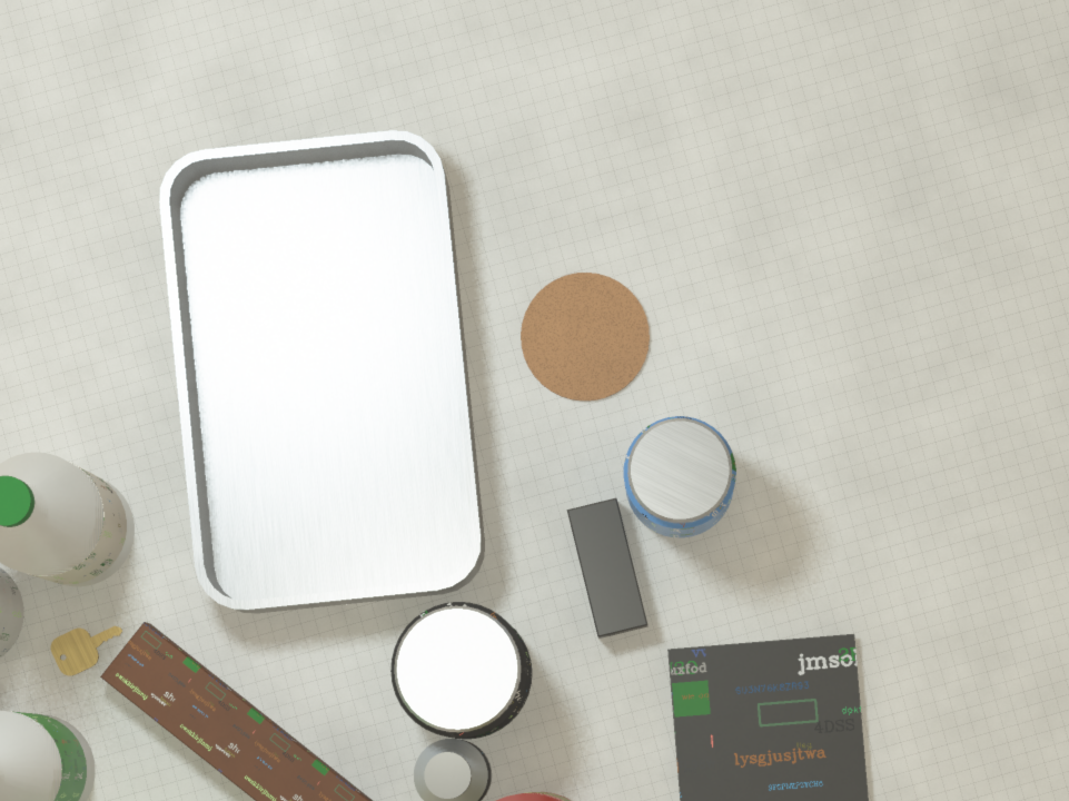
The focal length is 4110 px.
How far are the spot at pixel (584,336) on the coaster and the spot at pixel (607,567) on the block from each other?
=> Approx. 0.16 metres
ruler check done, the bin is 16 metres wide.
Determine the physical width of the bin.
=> About 0.19 metres, going by the photo. Is 16 metres a typo?
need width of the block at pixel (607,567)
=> Approx. 0.03 metres
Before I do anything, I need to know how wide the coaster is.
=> Approx. 0.09 metres
